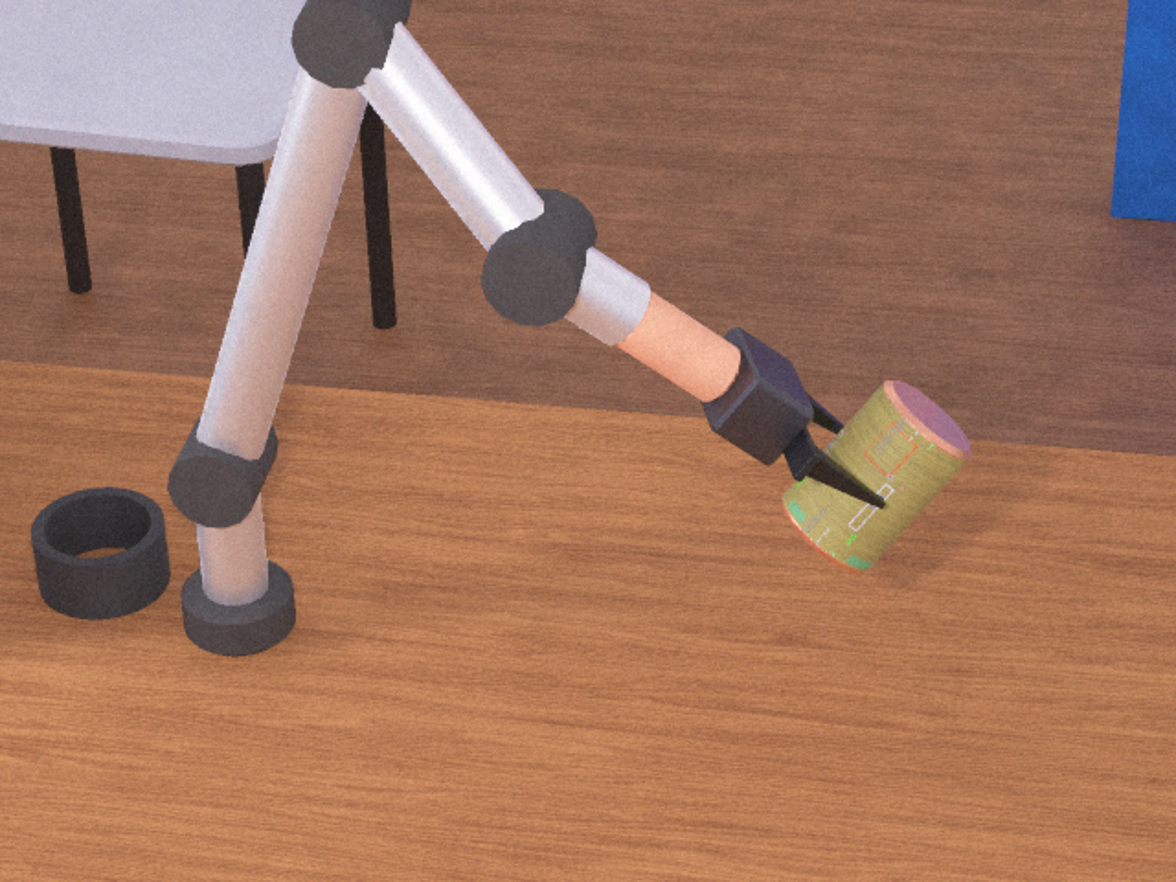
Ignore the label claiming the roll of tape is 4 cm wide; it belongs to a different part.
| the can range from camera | 202 cm |
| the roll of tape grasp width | 9 cm |
